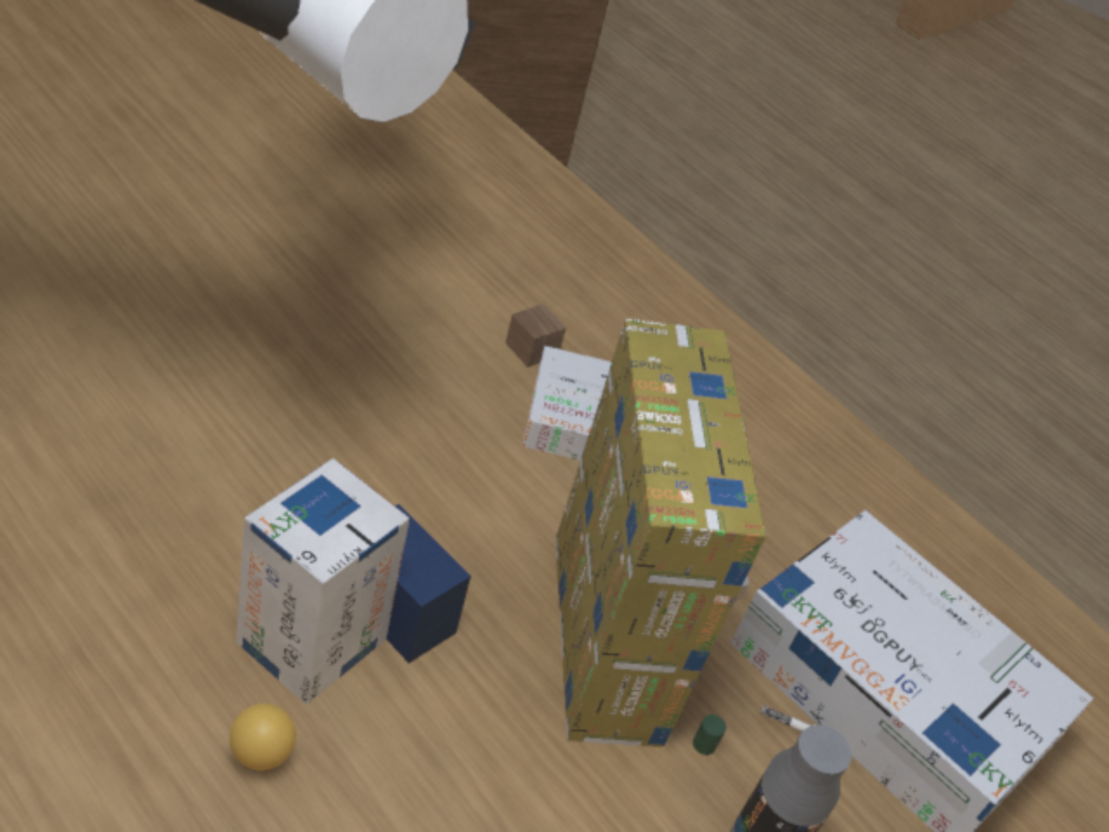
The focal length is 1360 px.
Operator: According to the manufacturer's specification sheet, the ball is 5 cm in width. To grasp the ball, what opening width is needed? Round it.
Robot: 5 cm
